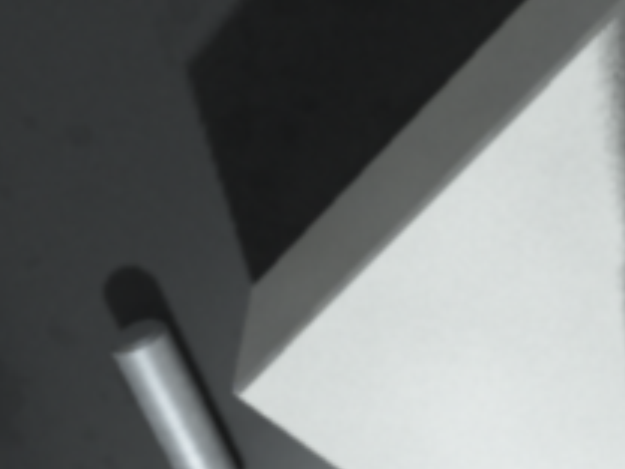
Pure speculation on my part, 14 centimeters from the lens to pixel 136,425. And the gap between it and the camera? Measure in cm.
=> 17.2 cm.
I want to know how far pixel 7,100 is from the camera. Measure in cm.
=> 15.2 cm.
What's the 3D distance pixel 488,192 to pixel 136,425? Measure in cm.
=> 7.9 cm.
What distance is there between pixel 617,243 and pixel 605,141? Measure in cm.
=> 1.3 cm.
